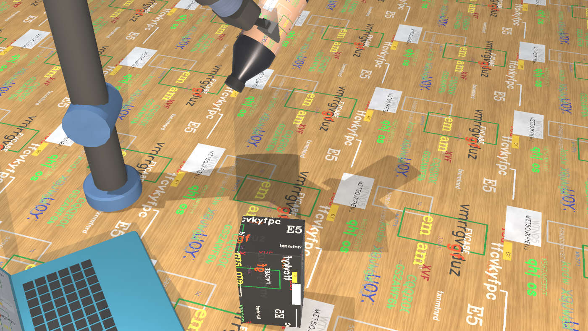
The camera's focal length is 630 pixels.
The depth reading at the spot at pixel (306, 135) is 52.6 inches.
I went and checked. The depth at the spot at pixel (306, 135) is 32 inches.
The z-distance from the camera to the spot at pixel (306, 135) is 32 inches.
